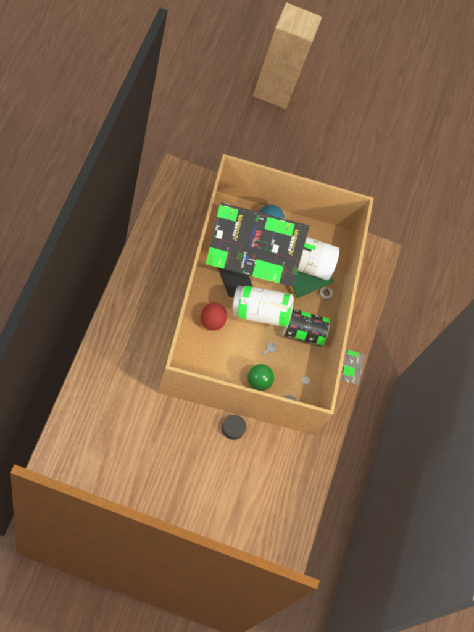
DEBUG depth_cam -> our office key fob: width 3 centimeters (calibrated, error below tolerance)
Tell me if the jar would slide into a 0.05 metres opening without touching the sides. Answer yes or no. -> no
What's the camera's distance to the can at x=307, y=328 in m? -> roughly 2.52 metres
